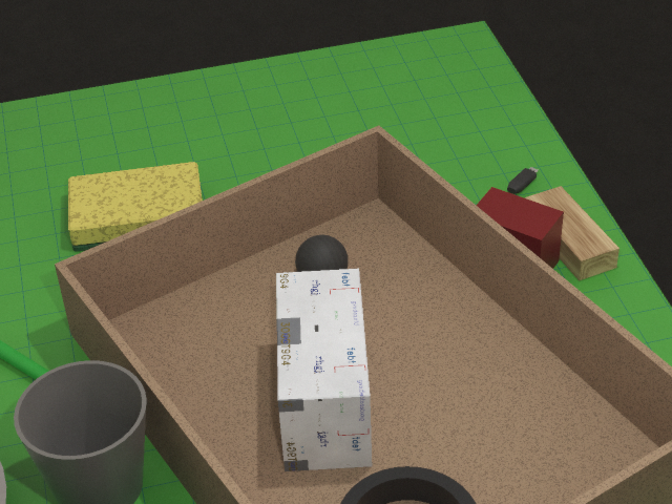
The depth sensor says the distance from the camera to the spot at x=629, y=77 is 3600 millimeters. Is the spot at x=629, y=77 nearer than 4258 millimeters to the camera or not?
Yes.
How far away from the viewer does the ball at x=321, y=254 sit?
Approx. 1323 millimeters.
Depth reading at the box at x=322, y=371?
Approx. 1140 millimeters.
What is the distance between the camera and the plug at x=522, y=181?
Approx. 1468 millimeters.
